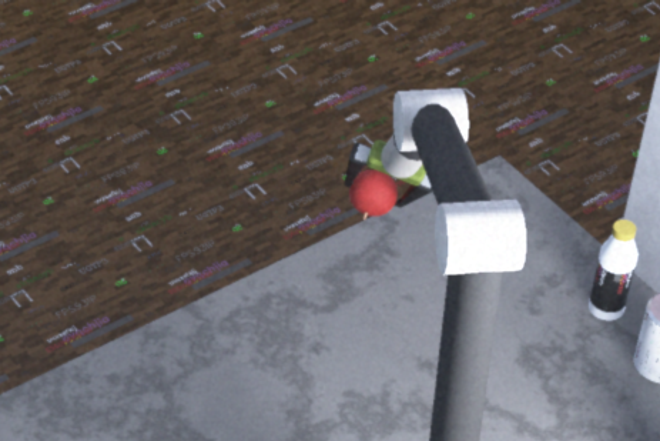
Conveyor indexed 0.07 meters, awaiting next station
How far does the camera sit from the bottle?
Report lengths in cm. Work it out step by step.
True size ≈ 4.6 cm
Edge pixels: (598, 265), (631, 273)
Size in the image = sqrt((631 - 598)^2 + (273 - 265)^2) = 34 px
Focal length ≈ 1950 px
Depth = focal length * true size / size in the image = 1950 * 4.6 / 34 = 263.8 cm
